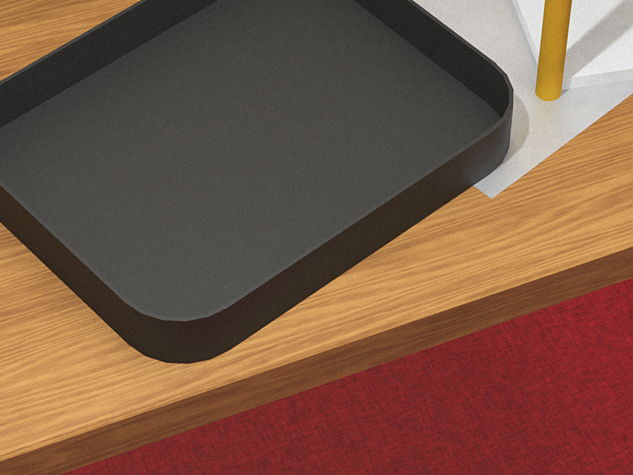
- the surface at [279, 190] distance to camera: 45 inches
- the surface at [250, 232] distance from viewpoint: 45 inches
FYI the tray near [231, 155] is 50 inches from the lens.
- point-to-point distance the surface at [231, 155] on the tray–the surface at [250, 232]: 2 inches
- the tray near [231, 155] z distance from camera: 50 inches
